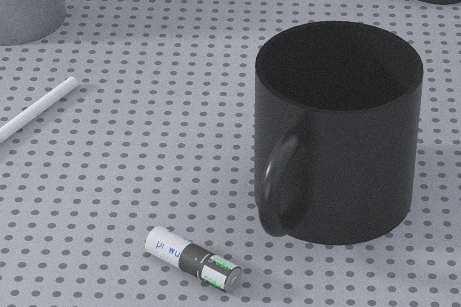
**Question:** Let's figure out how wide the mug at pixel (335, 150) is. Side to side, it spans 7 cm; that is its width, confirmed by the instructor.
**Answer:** Measured across, the mug at pixel (335, 150) comes to 7 cm.

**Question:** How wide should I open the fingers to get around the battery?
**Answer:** For the battery, the width is 1.2 cm.

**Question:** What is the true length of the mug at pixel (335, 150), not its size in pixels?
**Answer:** The longest visible dimension of the mug at pixel (335, 150) is 9.9 cm.

